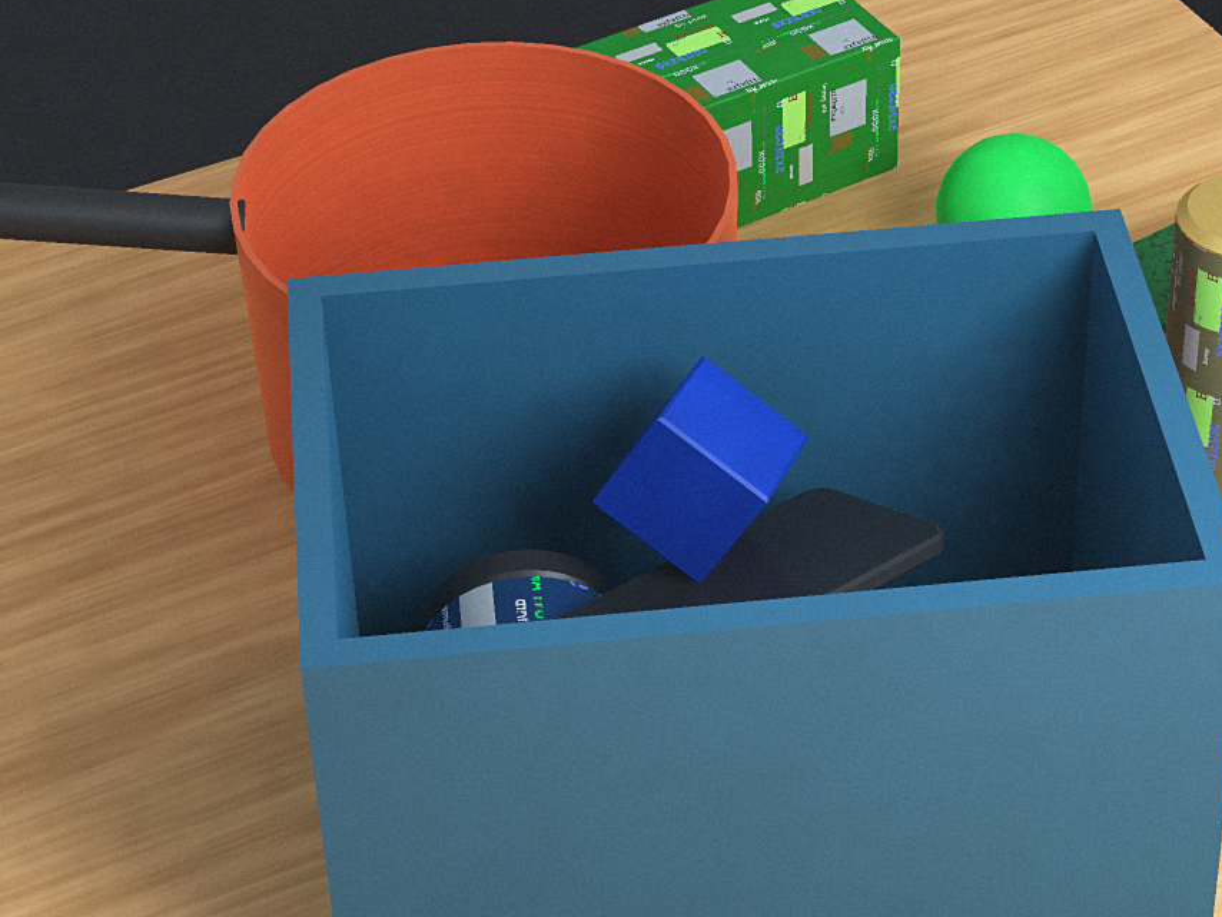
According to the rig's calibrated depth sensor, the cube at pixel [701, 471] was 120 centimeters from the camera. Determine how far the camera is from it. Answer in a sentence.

The camera is 120 centimeters from the cube at pixel [701, 471].

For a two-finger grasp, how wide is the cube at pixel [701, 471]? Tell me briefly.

4.9 centimeters

